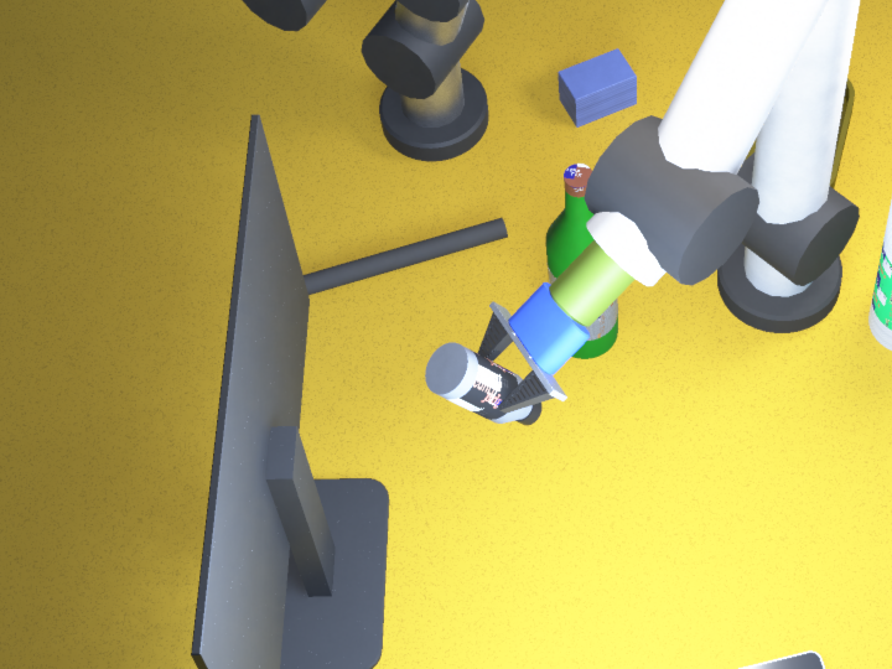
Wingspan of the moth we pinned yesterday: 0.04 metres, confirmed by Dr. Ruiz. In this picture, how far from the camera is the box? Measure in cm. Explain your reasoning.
Physical span ≈ 9.6 cm
Opposite edges: (562, 102), (634, 73)
Span in pixels = √((634 - 562)² + (102 - 73)²) = 78 px
Focal length ≈ 1810 px
Distance from the camera = focal length × physical span / span in pixels = 1810 × 9.6 / 78 = 222.8 cm
